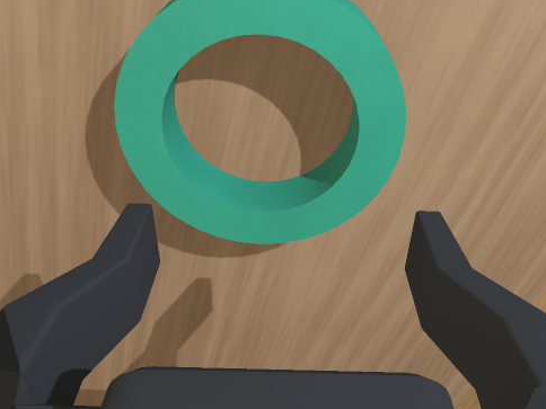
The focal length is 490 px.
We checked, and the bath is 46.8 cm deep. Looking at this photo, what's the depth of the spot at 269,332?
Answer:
29.1 cm
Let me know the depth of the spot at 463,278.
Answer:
11 cm
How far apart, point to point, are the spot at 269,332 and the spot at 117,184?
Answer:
12.4 cm
